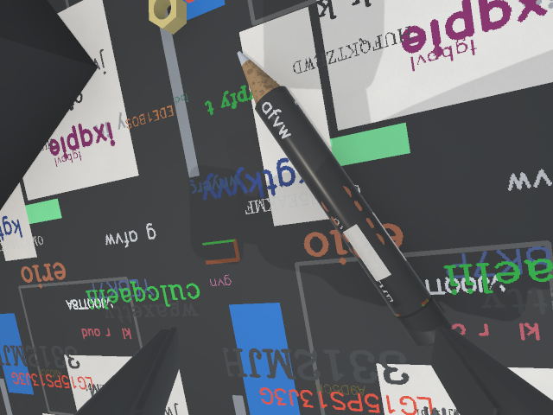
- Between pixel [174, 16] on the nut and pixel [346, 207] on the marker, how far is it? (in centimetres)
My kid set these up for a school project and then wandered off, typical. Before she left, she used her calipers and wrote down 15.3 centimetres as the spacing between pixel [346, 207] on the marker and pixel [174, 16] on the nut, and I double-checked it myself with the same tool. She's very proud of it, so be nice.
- 15.3 centimetres, going by the figure you gave.
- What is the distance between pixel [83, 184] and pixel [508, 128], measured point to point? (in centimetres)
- 27.9 centimetres
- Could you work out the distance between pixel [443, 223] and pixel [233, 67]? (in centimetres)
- I get 15 centimetres.
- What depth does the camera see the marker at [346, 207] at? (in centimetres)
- That's 17.1 centimetres.
